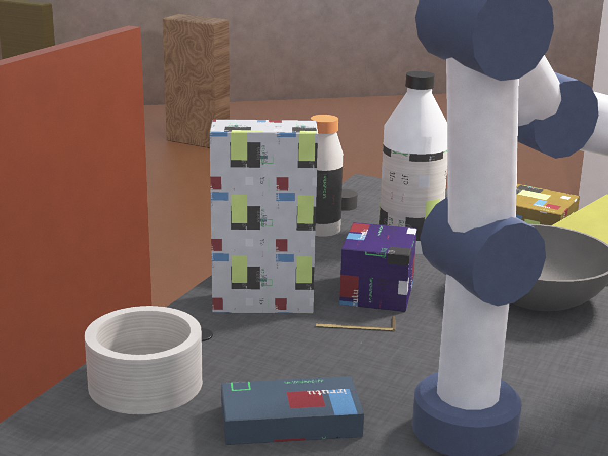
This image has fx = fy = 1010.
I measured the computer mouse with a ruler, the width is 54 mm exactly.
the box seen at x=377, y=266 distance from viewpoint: 947 mm
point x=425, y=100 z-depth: 1047 mm
